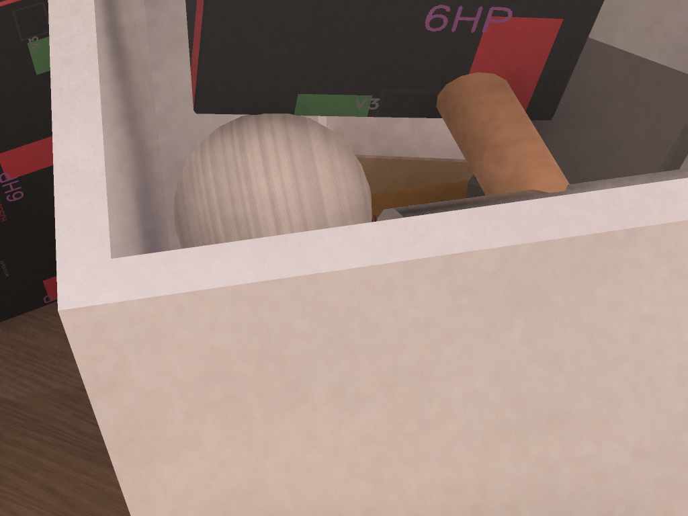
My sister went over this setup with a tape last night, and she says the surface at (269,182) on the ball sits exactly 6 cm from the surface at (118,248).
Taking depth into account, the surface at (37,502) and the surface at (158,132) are 16 cm apart.
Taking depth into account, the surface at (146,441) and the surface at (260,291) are 6 cm apart.
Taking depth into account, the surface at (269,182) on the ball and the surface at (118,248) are 6 cm apart.
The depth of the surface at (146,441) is 26 cm.
